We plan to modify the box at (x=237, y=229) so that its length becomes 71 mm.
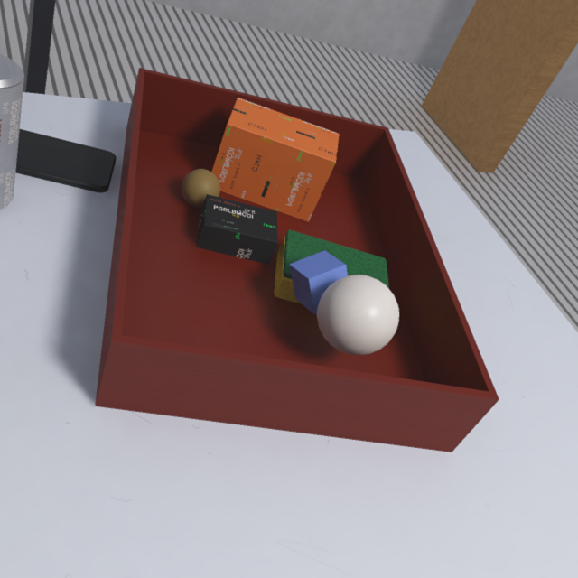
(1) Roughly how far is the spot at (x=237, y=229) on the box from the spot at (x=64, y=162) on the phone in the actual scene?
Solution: The segment joining the spot at (x=237, y=229) on the box and the spot at (x=64, y=162) on the phone has a length of 196 mm.
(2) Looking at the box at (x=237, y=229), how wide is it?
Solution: The width across the box at (x=237, y=229) works out to 55 mm.
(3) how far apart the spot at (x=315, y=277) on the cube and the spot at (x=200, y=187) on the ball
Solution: In the real scene, the spot at (x=315, y=277) on the cube and the spot at (x=200, y=187) on the ball are separated by 177 mm, point to point.
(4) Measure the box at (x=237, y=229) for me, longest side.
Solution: The true length of the box at (x=237, y=229), not its pixel size, is 78 mm.
